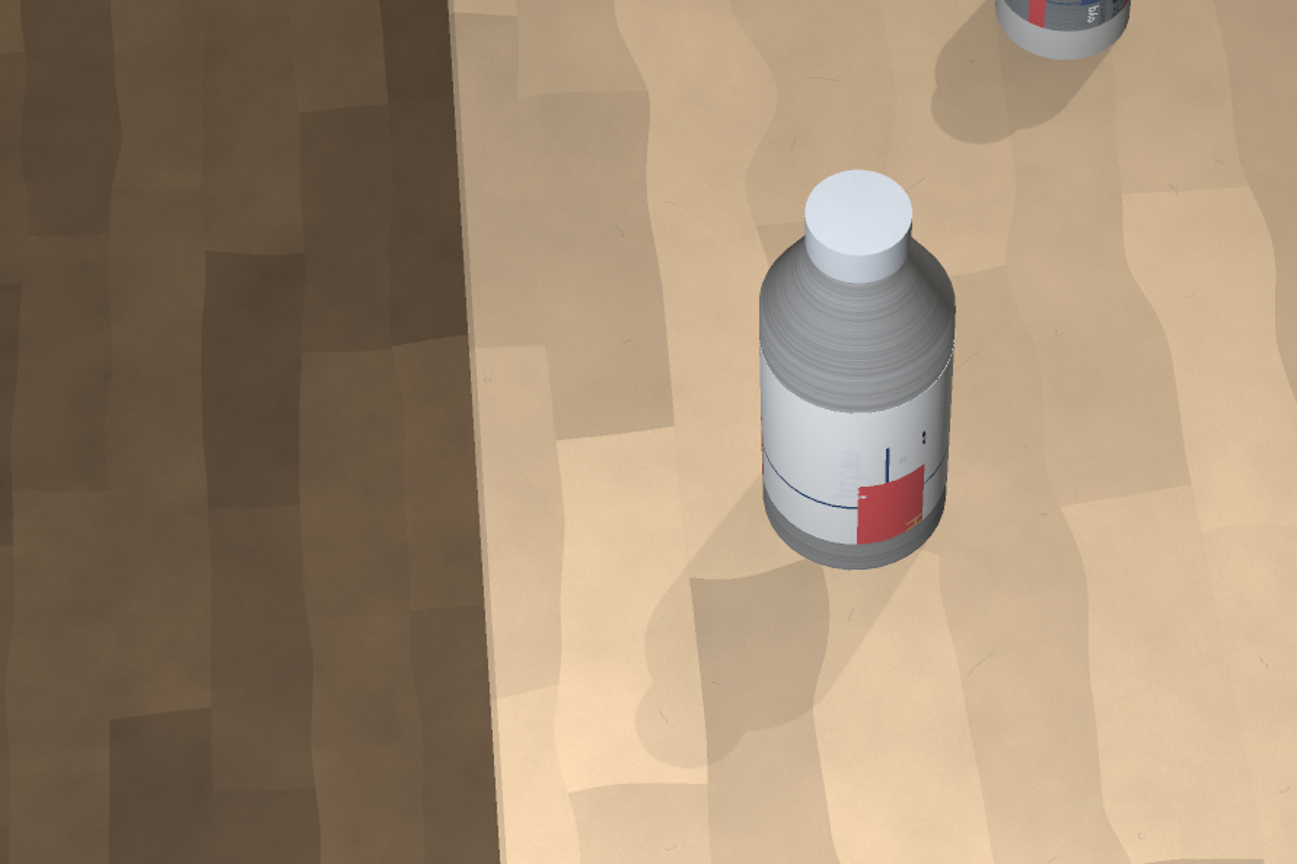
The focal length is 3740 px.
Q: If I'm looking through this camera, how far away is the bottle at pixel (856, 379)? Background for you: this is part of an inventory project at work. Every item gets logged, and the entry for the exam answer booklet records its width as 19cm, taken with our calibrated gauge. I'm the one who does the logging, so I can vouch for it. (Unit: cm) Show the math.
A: Real span ≈ 5.6 cm
Edges: (759, 370), (952, 370)
Span in pixels = 952 - 759 = 193 px
Distance = focal length · real span / span in pixels = 3740 · 5.6 / 193 = 108.5 cm
